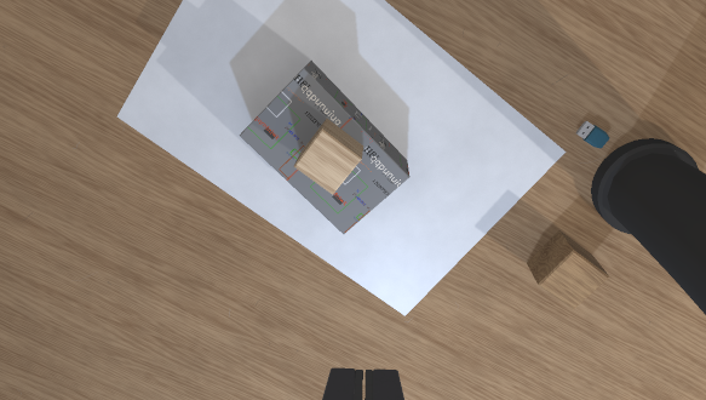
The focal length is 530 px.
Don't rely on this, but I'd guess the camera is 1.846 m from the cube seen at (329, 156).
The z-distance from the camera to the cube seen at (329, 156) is 0.417 m.
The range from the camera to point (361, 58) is 0.478 m.
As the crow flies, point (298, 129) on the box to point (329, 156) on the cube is 0.051 m.
